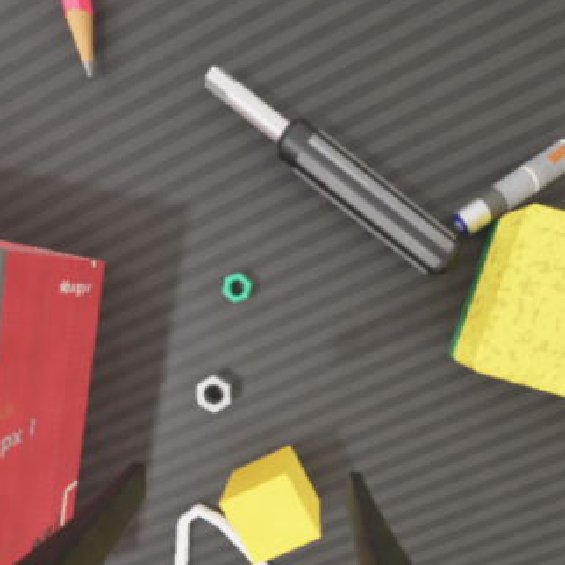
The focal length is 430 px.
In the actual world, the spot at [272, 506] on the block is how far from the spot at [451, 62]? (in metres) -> 0.173 metres.
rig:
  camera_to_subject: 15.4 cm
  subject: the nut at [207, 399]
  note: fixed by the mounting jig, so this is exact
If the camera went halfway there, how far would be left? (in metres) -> 0.077 metres.
